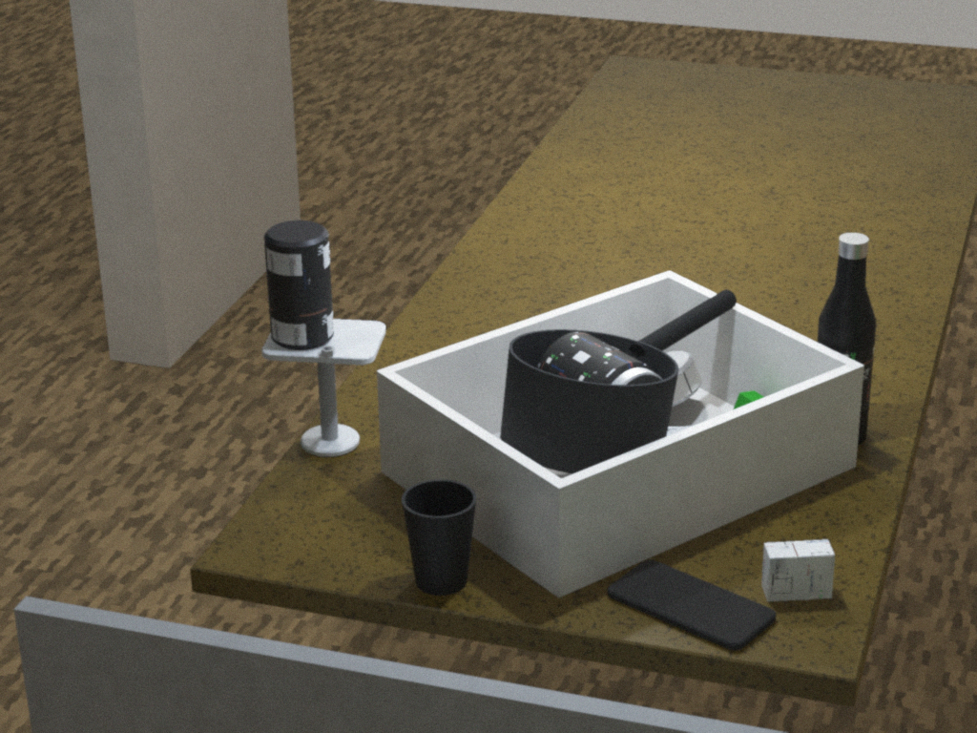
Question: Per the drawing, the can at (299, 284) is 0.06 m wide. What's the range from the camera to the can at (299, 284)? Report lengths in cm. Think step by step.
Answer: True size = 6.0 cm (your figure)
Edges: (267, 287), (330, 283)
Size in pixels = sqrt((330 - 267)^2 + (287 - 283)^2) = 63 px
Focal length ≈ 1950 px
Depth = focal length * true size / size in pixels = 1950 * 6.0 / 63 = 185.7 cm
